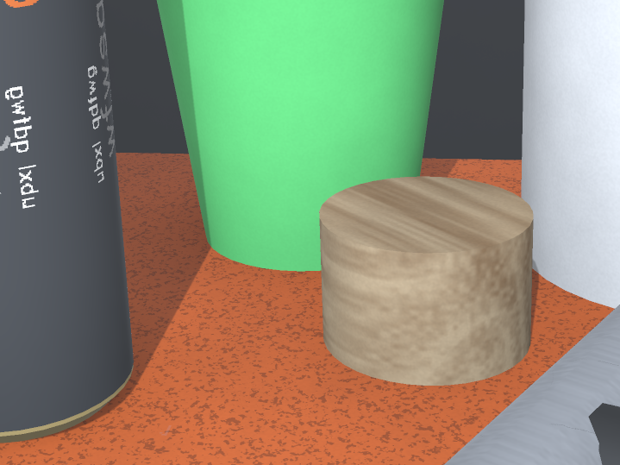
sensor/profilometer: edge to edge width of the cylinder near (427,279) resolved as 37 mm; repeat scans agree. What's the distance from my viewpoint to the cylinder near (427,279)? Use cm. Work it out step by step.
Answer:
Physical span = 3.7 cm (your figure)
Edge pixels: (322, 281), (531, 281)
Span in pixels = 531 - 322 = 209 px
Focal length ≈ 1150 px
Depth = focal length · physical span / span in pixels = 1150 · 3.7 / 209 = 20.4 cm
